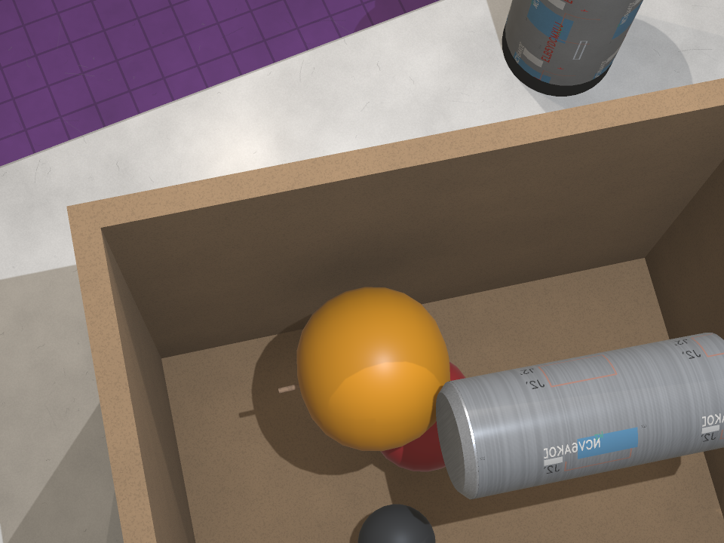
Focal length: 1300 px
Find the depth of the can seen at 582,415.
56.4 cm
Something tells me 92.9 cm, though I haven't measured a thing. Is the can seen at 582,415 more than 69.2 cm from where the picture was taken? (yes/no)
No
